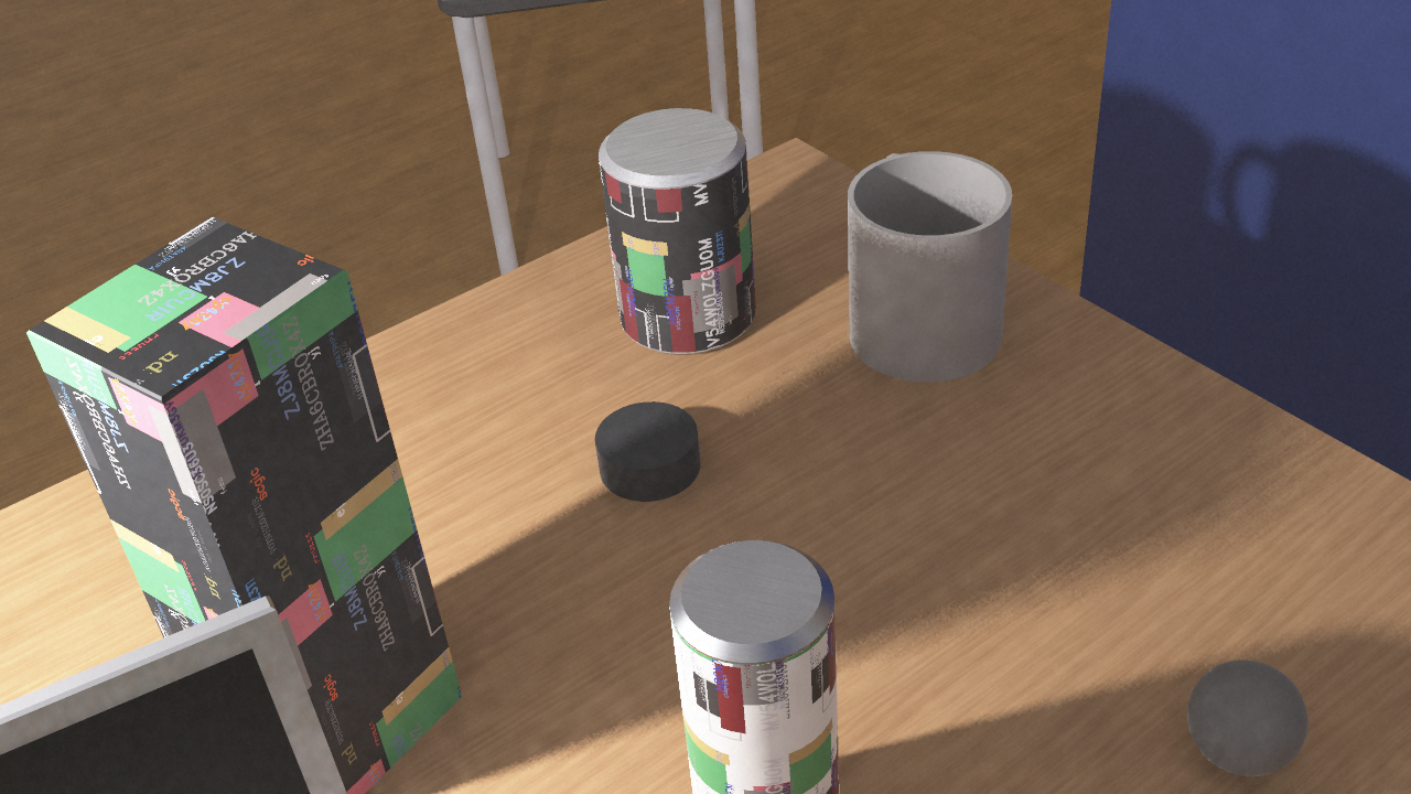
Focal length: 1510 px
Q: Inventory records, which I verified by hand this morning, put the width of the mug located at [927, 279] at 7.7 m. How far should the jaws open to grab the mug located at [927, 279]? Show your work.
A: 7.7 m can't be right, so I'll go by the picture.
Distance: about 74.2 cm
Edge pixels: (849, 266), (1006, 266)
Span in the image = 1006 - 849 = 157 px
Actual span = distance * span in the image / focal length = 74.2 * 157 / 1510 = 7.7 cm
